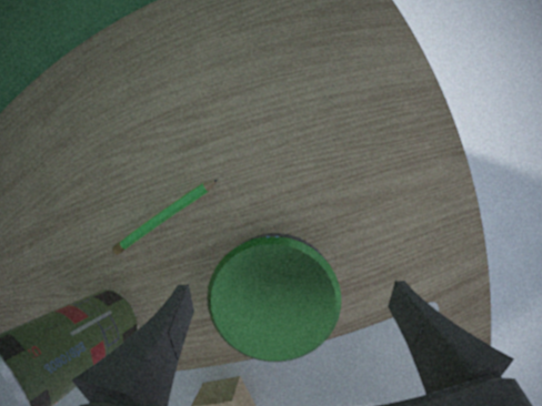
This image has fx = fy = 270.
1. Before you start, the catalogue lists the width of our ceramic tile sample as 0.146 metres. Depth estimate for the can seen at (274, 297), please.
0.152 metres
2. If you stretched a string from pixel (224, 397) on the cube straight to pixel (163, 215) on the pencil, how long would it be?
0.143 metres
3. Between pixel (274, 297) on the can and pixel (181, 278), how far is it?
0.082 metres
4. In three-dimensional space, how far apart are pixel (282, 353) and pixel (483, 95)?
1.223 metres
